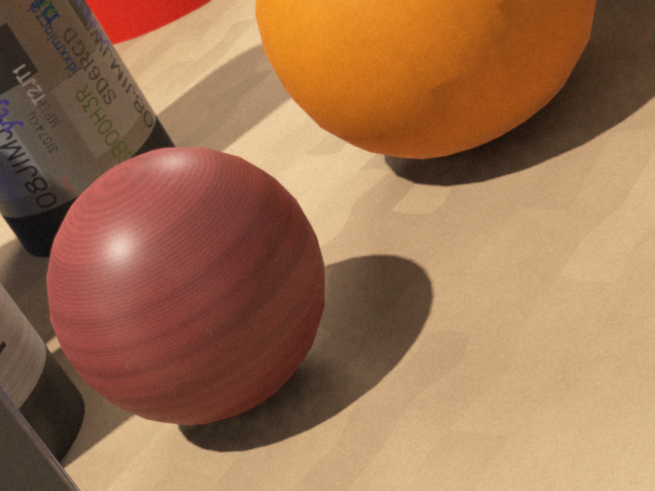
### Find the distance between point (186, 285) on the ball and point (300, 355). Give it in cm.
3.2

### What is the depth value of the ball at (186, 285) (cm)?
26.4

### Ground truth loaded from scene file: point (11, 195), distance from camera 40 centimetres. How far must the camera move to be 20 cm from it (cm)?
20

